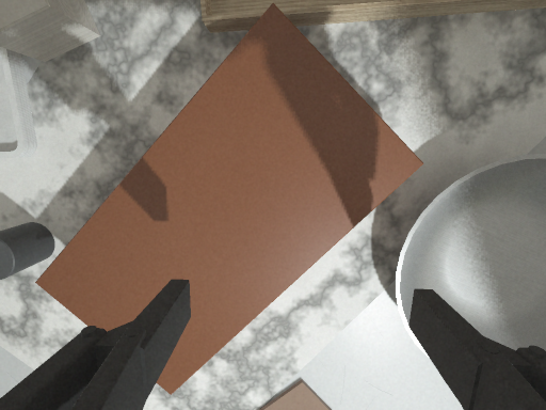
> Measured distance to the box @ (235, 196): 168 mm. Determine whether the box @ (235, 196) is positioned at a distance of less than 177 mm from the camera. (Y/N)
Y
